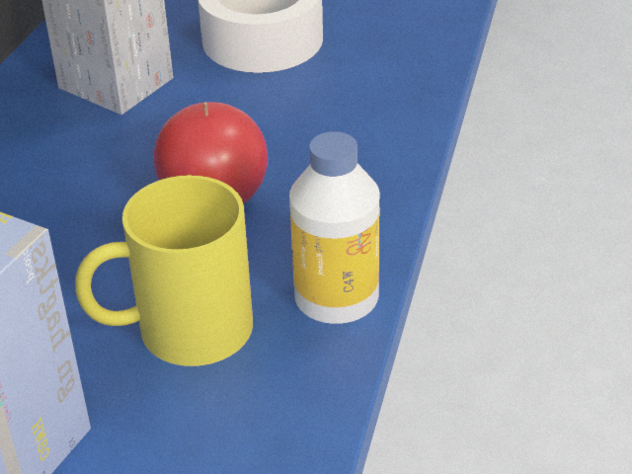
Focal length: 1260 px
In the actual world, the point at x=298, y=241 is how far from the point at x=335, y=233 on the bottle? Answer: 1.2 inches
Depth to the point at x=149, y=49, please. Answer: 41.1 inches
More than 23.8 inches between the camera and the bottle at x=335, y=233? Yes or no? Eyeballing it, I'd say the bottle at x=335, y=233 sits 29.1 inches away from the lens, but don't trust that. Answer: yes
